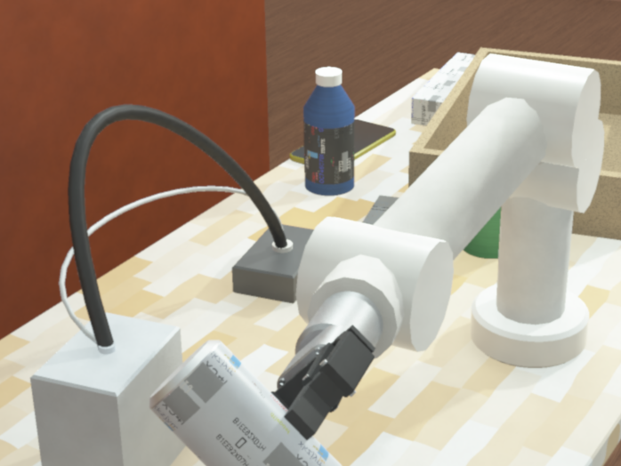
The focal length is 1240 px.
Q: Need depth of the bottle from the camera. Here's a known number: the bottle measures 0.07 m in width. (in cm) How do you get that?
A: Real size = 7.0 cm (given)
Edge pixels: (303, 131), (354, 131)
Size in pixels = 354 - 303 = 51 px
Distance from the camera = focal length × real size / size in pixels = 1240 × 7.0 / 51 = 170.2 cm
